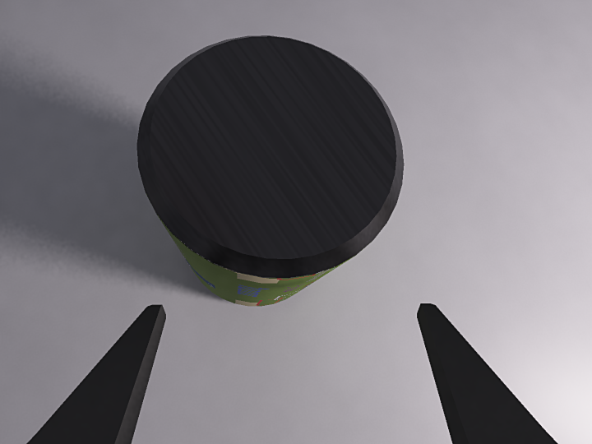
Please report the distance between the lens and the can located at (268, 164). 97 mm
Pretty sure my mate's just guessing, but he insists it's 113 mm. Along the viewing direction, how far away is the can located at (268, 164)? 97 mm
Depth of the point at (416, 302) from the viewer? 208 mm
